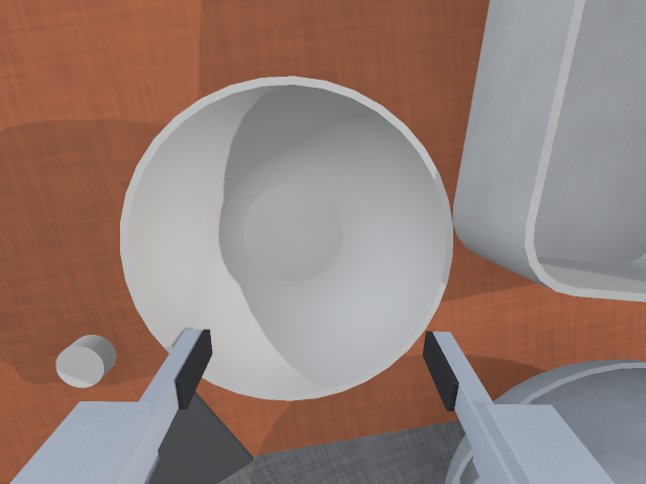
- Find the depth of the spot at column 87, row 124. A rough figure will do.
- Depth: 17 cm.
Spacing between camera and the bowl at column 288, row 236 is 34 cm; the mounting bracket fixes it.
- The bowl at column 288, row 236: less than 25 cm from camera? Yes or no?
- no
